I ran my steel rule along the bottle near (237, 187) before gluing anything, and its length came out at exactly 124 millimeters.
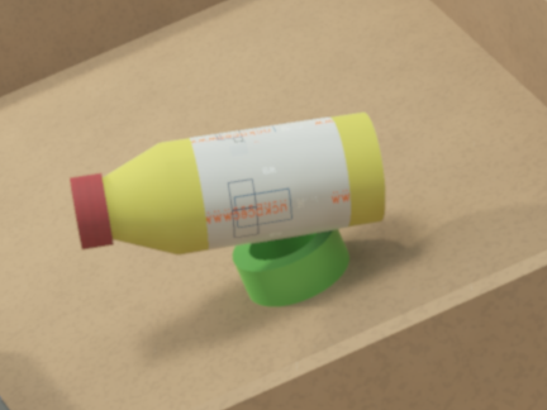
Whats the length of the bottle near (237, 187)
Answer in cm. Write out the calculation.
Real span ≈ 12.4 cm (from the question)
No estimate is needed, so the answer is 12.4 cm.
